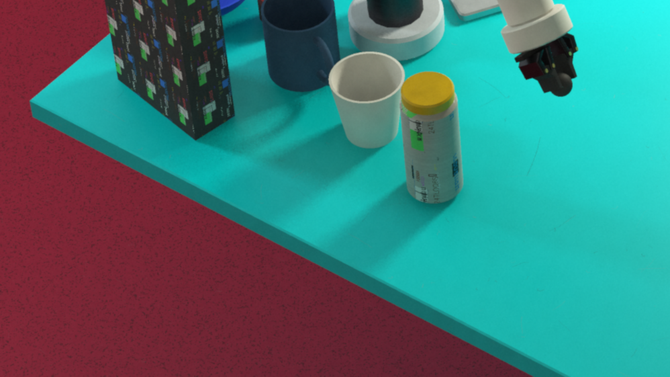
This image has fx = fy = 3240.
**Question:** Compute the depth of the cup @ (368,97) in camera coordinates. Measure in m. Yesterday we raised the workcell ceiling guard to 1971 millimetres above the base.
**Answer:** 3.75 metres

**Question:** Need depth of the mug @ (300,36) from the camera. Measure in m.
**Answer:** 3.74 metres

